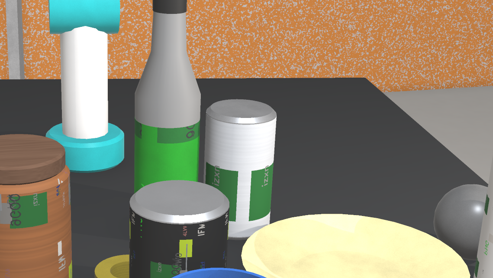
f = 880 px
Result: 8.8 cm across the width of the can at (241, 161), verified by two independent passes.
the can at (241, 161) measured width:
8.8 cm
